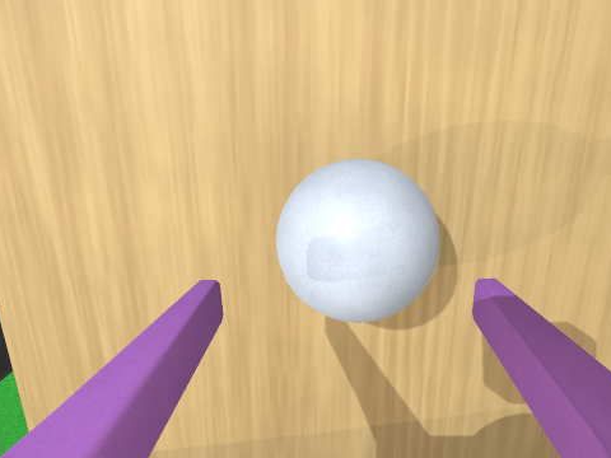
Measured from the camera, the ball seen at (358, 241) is 5.1 inches away.
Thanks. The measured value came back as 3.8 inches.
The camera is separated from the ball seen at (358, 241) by 3.8 inches.
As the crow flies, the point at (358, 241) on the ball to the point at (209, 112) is 2.9 inches.
